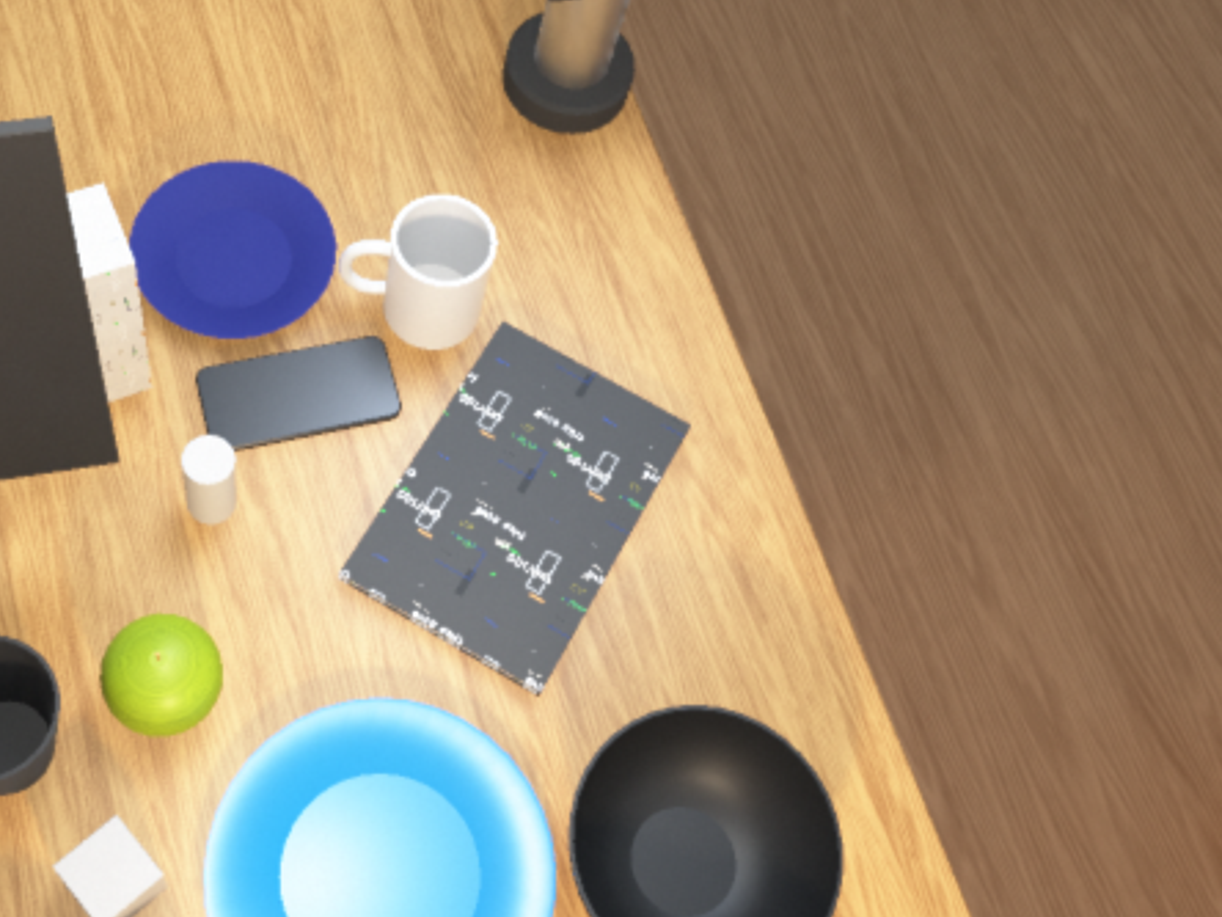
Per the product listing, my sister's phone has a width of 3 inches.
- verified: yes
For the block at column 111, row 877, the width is 1.8 inches.
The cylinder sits 43.9 inches from the camera.
